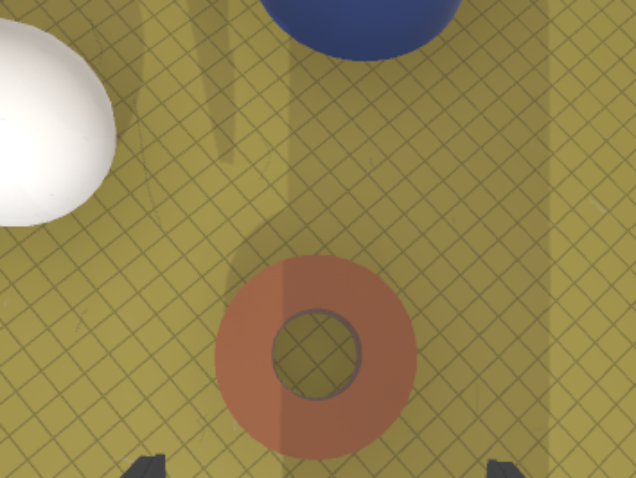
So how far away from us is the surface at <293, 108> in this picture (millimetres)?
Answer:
It's 233 millimeters away.
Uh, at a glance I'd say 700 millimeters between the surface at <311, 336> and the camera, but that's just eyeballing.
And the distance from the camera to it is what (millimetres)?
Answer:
That's 211 millimeters.
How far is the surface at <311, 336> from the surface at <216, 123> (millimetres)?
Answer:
Approximately 96 millimeters.
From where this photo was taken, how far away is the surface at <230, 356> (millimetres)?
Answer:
Depth: 190 millimeters.
